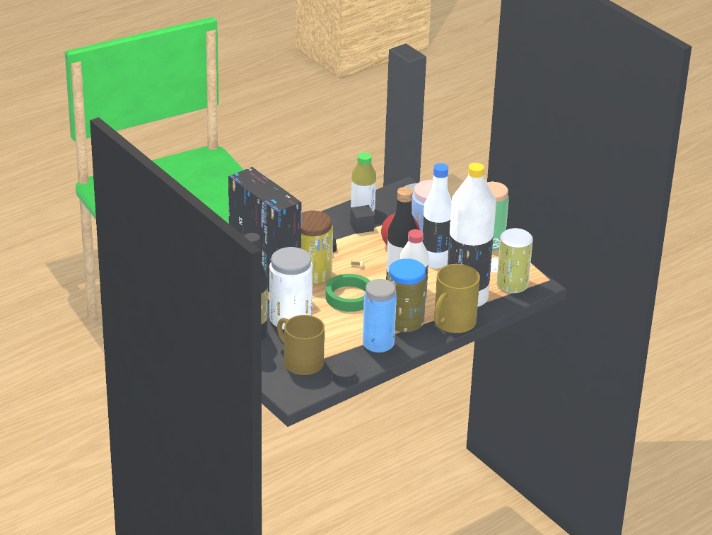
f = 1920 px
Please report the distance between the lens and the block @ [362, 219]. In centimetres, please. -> Approximately 410 centimetres.
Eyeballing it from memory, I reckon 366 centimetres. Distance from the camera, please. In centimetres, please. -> Approximately 410 centimetres.
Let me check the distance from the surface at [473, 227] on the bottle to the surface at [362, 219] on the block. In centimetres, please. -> Approximately 38 centimetres.
